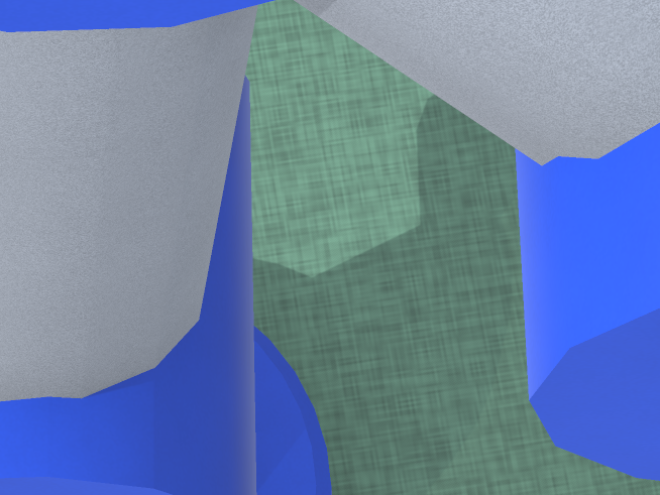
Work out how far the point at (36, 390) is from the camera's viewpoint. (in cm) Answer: 59 cm
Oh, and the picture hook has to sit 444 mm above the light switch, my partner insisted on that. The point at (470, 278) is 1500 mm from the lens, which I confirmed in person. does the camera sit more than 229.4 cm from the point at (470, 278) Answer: nope
